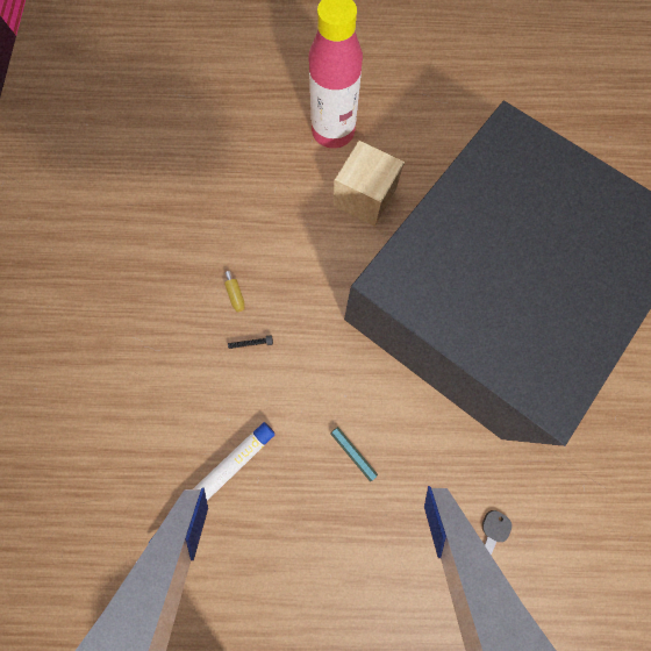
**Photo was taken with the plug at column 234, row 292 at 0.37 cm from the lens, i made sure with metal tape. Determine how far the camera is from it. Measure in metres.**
That 0.37 cm doesn't fit this picture. I'd estimate 0.37 m.

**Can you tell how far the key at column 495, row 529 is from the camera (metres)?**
0.331 m from the camera.

